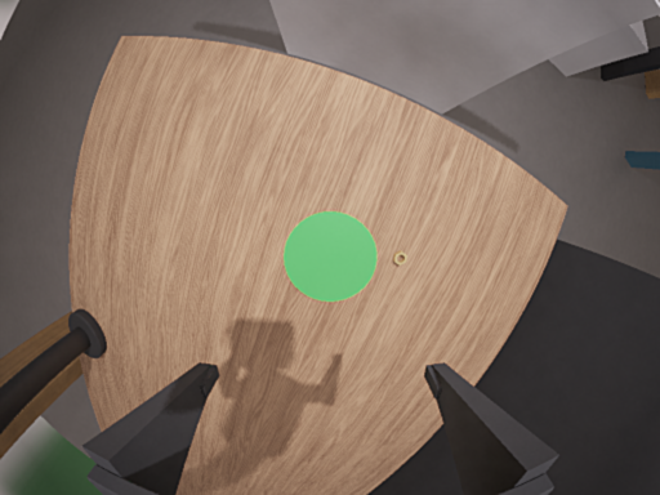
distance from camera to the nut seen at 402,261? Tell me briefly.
10.8 inches, roughly.
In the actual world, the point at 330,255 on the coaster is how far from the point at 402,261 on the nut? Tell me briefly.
roughly 3 inches
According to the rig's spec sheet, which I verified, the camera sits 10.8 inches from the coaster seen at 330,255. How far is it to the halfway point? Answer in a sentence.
That comes to 5.4 inches.
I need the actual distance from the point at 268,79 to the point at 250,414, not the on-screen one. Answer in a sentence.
I get 17.6 inches.
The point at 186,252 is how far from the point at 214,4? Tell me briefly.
52.6 inches
